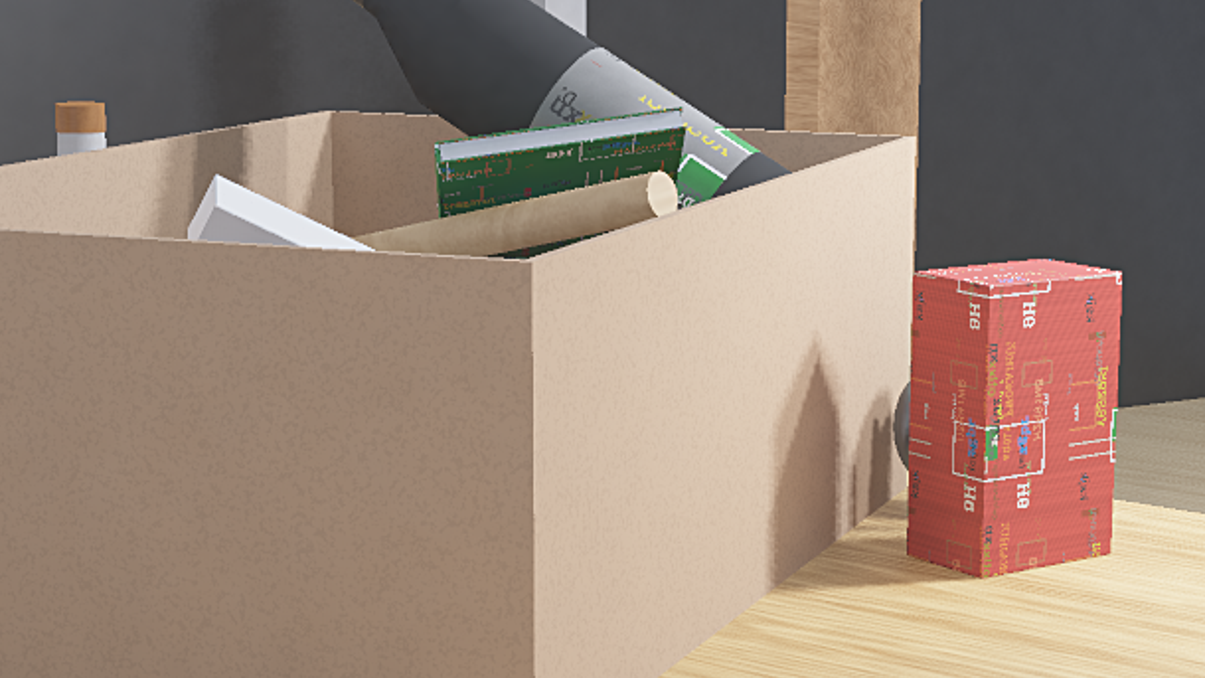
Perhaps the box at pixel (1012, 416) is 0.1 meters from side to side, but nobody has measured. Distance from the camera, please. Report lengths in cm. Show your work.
Real size ≈ 11.6 cm
Opposite edges: (911, 415), (1114, 421)
Size in the image = √((1114 − 911)² + (421 − 415)²) = 203 px
Focal length ≈ 2780 px
Distance = focal length × real size ÷ size in the image = 2780 × 11.6 ÷ 203 = 158.9 cm
